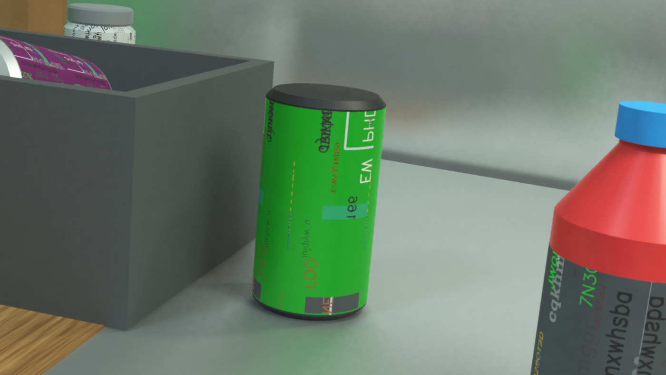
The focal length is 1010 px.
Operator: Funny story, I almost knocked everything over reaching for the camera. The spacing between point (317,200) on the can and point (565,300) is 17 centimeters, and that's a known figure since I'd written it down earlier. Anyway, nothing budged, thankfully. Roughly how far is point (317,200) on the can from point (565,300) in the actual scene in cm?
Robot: 17 centimeters
